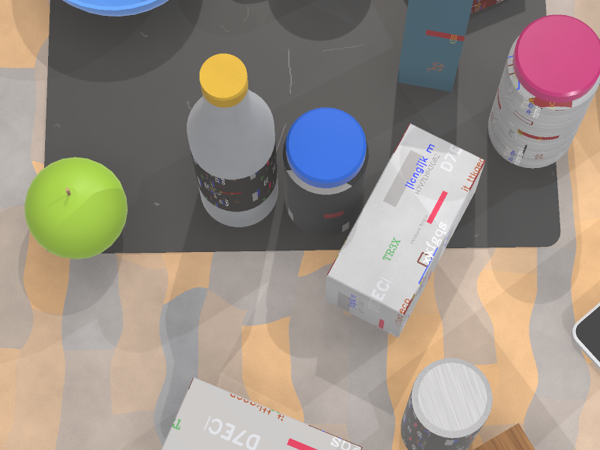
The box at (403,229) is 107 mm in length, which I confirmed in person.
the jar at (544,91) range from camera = 772 mm.
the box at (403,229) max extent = 107 mm.
